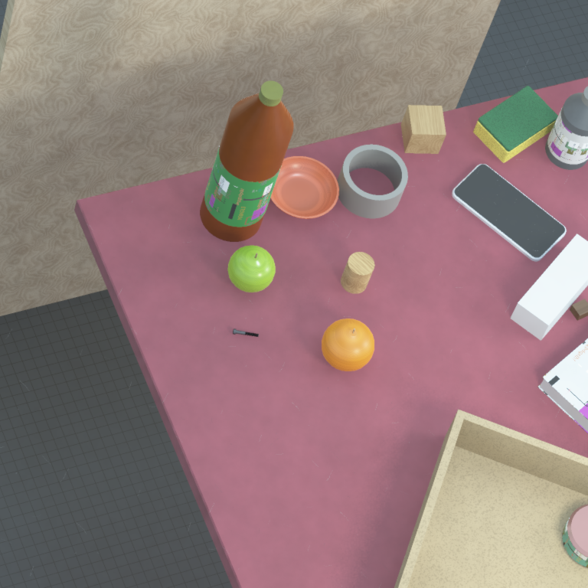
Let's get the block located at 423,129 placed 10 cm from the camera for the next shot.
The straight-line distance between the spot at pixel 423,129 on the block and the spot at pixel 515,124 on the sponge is 14 cm.
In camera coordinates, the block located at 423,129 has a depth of 473 cm.
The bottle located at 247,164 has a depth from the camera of 448 cm.
